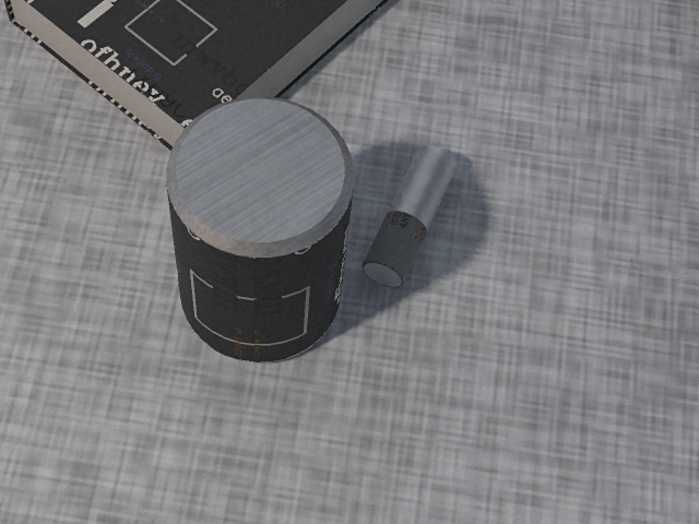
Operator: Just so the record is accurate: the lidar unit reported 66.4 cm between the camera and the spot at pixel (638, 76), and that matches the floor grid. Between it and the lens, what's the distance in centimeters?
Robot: The stated value is 66.4 cm.
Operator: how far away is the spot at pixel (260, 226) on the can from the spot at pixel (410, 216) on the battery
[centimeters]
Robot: I get 12.2 cm.
